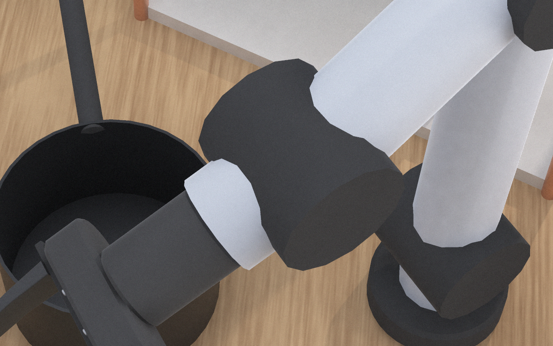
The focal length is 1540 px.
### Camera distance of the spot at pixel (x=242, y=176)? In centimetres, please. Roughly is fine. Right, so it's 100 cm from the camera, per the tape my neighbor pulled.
100 cm.

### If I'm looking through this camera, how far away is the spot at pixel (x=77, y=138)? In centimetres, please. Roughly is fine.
138 cm.

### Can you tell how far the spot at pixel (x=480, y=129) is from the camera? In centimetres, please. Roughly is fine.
114 cm.

